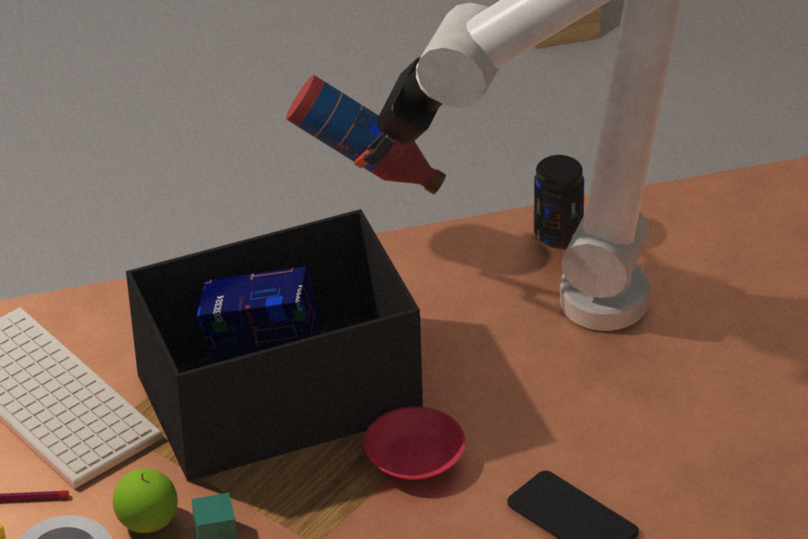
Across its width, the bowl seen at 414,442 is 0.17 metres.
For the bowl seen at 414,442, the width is 0.17 metres.
